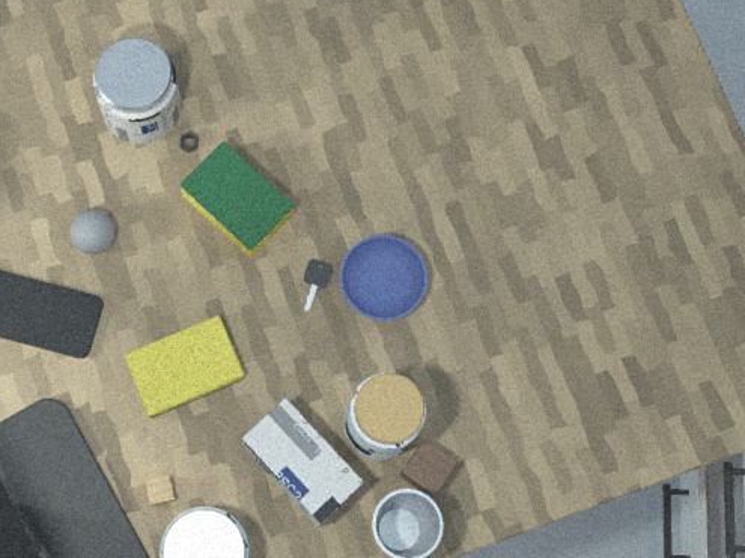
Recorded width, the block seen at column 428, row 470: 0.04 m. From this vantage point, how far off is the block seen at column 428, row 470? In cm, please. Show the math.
Actual span: about 4.0 cm (given)
Edge pixels: (410, 457), (444, 480)
Span in the image = sqrt((444 - 410)^2 + (480 - 457)^2) = 41 px
Focal length: about 1440 px
Distance from the camera = focal length * actual span / span in the image = 1440 * 4.0 / 41 = 140.5 cm
